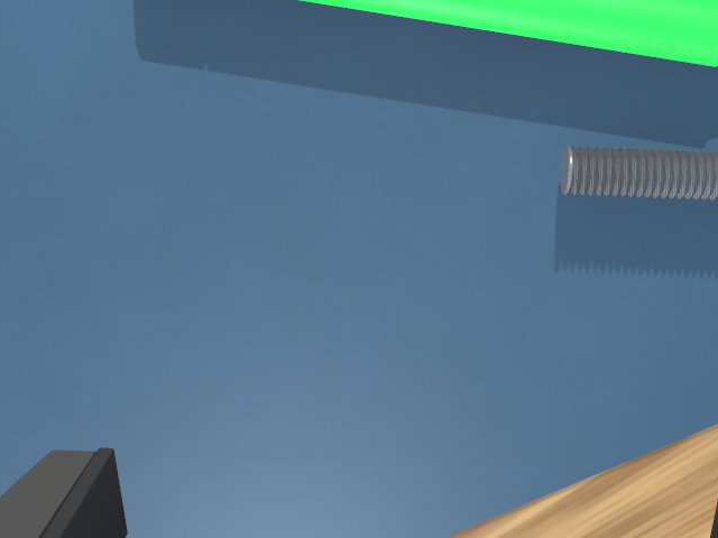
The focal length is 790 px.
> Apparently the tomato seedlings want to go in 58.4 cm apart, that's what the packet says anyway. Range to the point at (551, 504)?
Approximately 19.4 cm
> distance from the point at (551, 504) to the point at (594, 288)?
Approximately 6 cm
